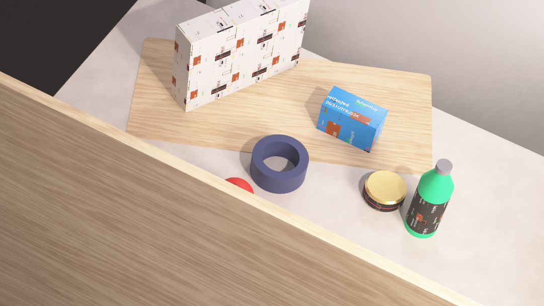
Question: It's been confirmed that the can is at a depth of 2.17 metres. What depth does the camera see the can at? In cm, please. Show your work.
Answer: Distance ≈ 217.0 cm, as given
Answer: 217.0 cm
